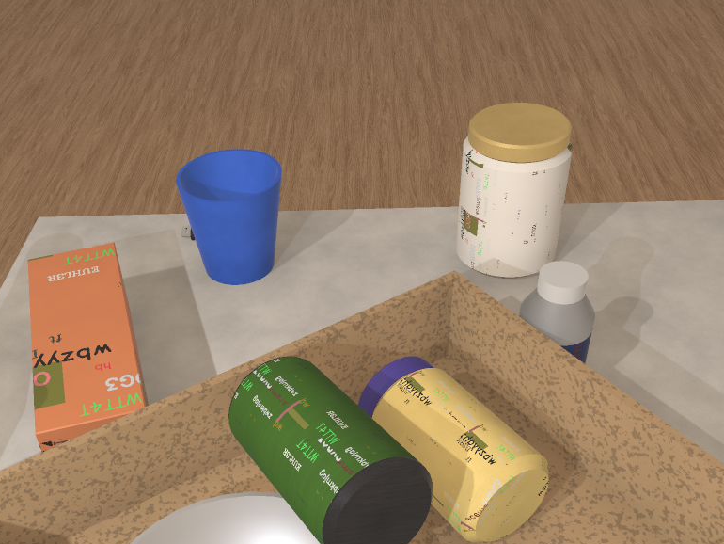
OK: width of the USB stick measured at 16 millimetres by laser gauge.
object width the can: 63 millimetres
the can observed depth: 430 millimetres
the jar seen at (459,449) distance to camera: 494 millimetres
